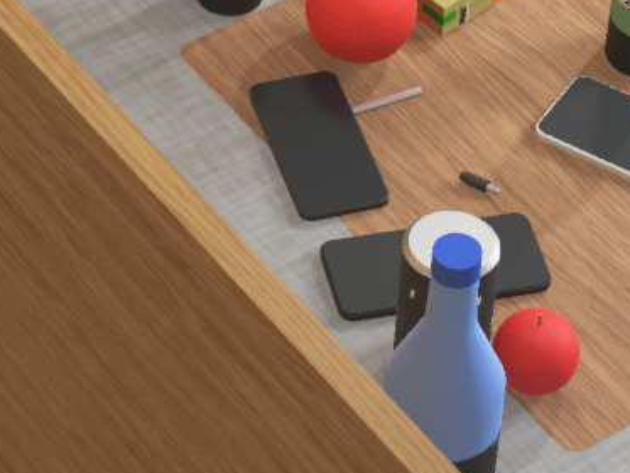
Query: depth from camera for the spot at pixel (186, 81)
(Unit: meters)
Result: 2.5
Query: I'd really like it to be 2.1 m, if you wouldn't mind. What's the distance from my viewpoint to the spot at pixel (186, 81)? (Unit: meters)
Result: 2.5
